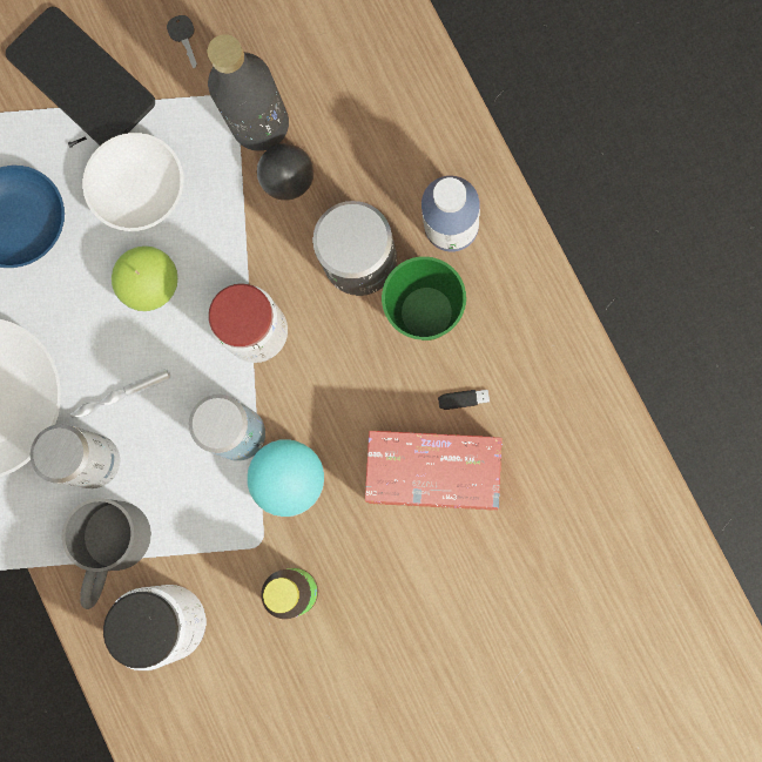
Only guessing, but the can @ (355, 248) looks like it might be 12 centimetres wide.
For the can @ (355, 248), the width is 7 centimetres.
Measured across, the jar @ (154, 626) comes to 7 centimetres.
